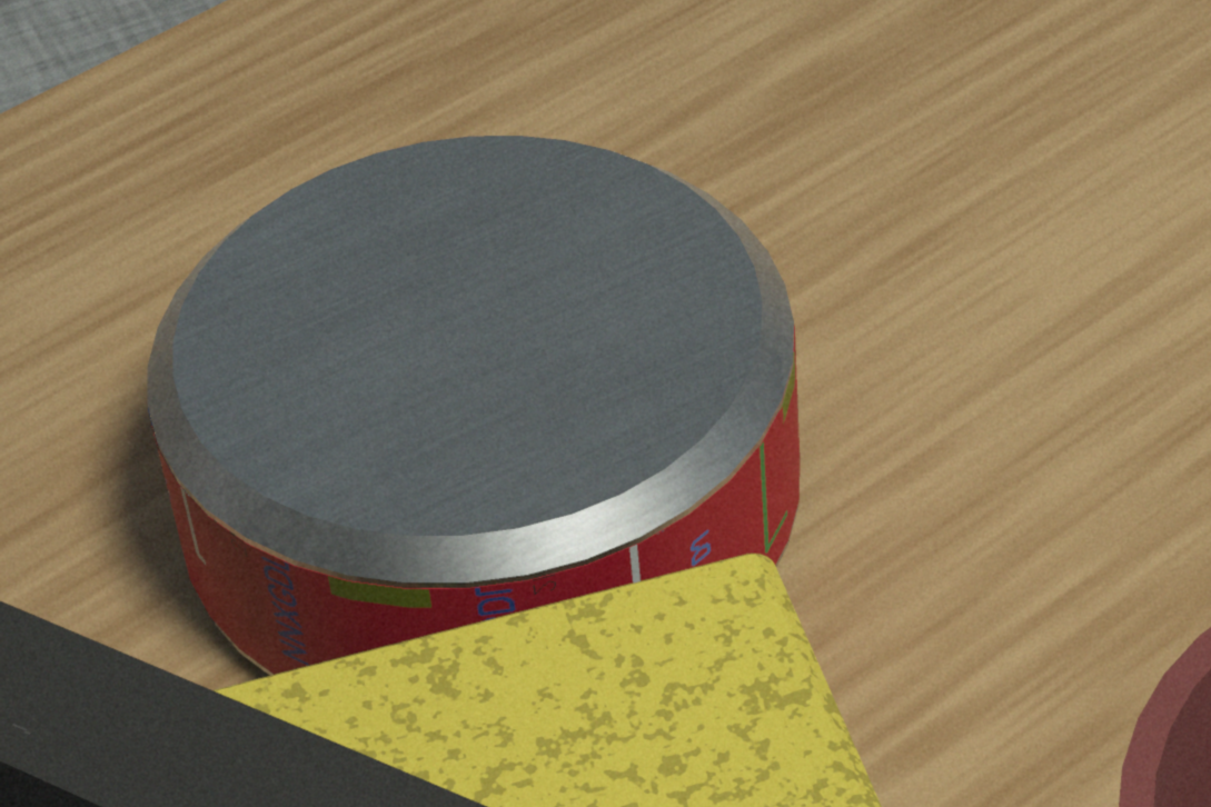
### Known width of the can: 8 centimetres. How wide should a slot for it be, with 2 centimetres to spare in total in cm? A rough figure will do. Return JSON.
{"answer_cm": 10}

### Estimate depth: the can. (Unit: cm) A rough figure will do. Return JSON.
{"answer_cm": 36}

